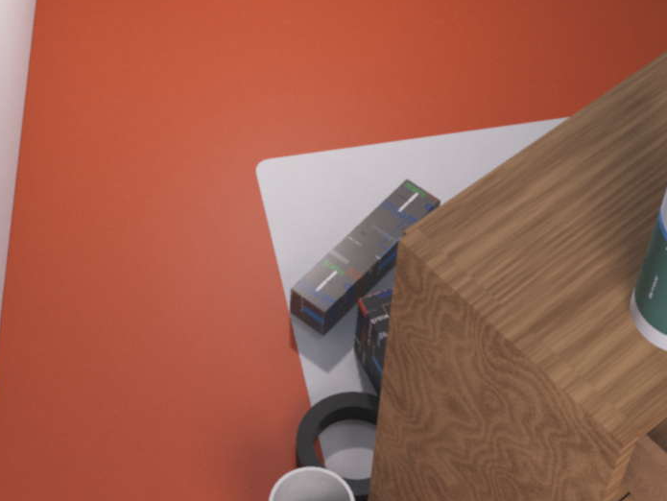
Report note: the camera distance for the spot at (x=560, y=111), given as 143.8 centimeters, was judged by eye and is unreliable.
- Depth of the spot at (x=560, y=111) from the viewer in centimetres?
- I'd estimate 173.7 centimeters.
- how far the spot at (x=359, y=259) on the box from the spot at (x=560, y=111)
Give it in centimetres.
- Looks like 32.7 centimeters.
